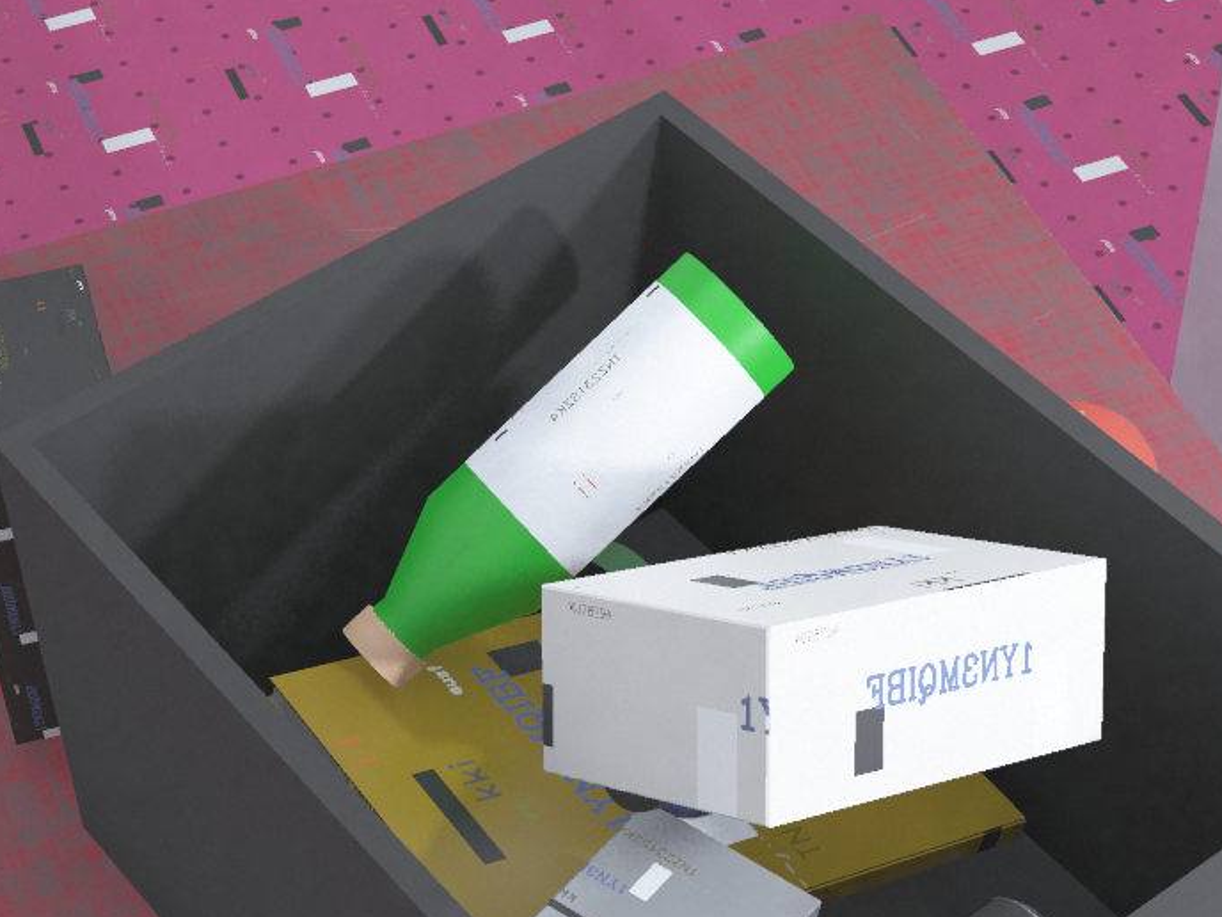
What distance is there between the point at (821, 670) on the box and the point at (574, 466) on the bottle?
Measured in 3D, the distance from the point at (821, 670) on the box to the point at (574, 466) on the bottle is 0.193 m.
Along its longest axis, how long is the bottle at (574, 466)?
The overall length of the bottle at (574, 466) works out to 0.181 m.
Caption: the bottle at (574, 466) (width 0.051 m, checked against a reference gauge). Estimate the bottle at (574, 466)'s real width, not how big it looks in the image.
Edge to edge, the bottle at (574, 466) spans 0.051 m.
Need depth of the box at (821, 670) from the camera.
Relative to the camera, the box at (821, 670) sits at a depth of 0.82 m.
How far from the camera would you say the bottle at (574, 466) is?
The z-distance from the camera to the bottle at (574, 466) is 0.975 m.
